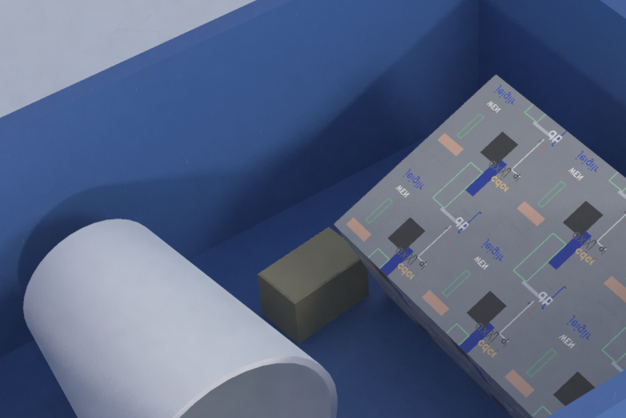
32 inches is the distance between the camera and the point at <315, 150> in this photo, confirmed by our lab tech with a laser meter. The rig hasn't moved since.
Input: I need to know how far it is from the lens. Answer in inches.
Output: 32 inches
